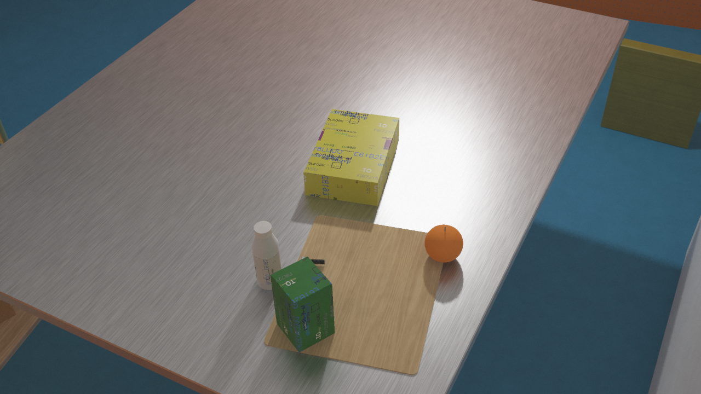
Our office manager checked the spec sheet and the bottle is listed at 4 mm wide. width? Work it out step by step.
4 mm can't be right, so I'll go by the picture.
Depth ~ 131.9 cm
Opposite edges: (253, 257), (279, 253)
Apparent size = sqrt((279 - 253)**2 + (257 - 253)**2) = 26 px
Focal length ~ 770 px
Physical size = depth * apparent size / focal length = 131.9 * 26 / 770 = 4.5 cm
